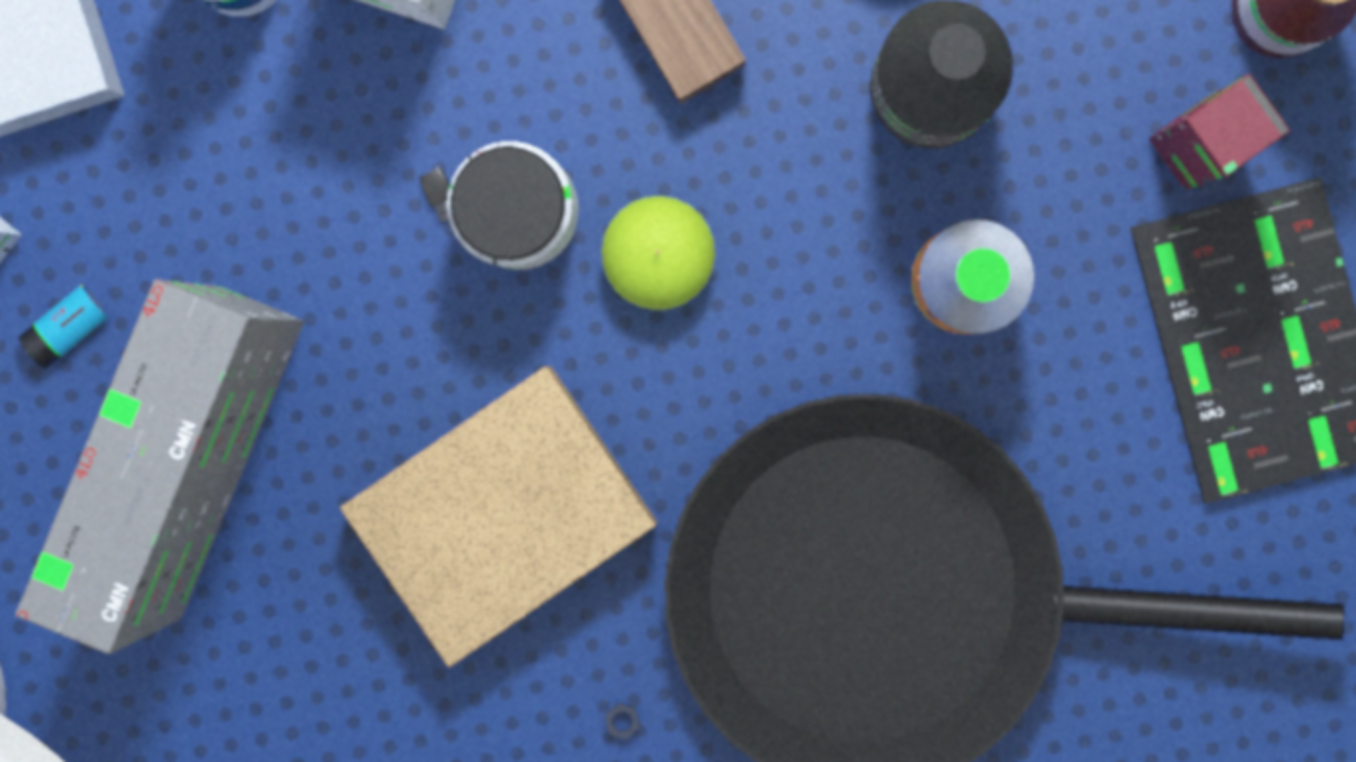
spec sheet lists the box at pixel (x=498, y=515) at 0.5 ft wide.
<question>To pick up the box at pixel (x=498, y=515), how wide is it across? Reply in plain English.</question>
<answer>From what you told me, 0.5 ft.</answer>
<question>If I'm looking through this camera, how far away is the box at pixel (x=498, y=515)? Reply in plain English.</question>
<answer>8.1 ft from the camera.</answer>
